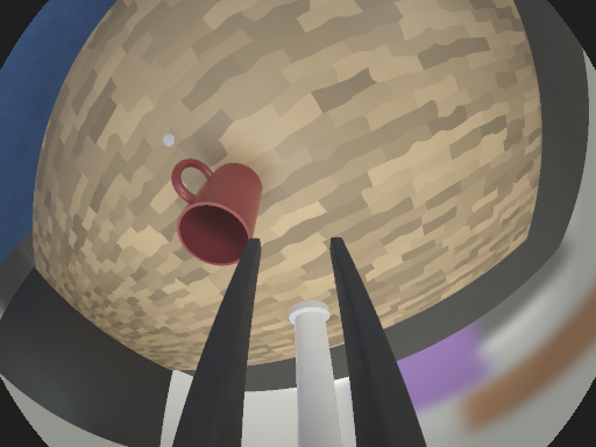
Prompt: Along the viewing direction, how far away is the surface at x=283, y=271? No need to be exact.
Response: Measured from the camera, the surface at x=283, y=271 is 36 centimetres away.

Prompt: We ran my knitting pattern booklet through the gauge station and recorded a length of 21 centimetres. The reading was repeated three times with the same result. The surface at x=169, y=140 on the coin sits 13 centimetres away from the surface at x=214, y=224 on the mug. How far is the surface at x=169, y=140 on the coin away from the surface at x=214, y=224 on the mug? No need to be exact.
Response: The straight-line distance between the surface at x=169, y=140 on the coin and the surface at x=214, y=224 on the mug is 13 centimetres.

